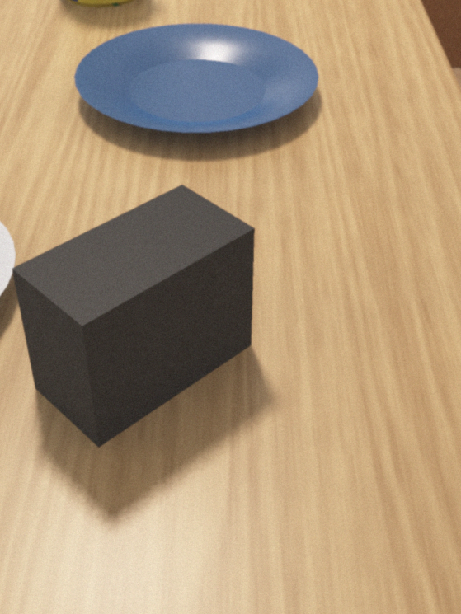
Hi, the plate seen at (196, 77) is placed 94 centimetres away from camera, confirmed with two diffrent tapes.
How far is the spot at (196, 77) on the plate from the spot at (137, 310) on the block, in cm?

49.3 centimetres.

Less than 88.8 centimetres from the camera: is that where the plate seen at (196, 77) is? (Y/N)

N.

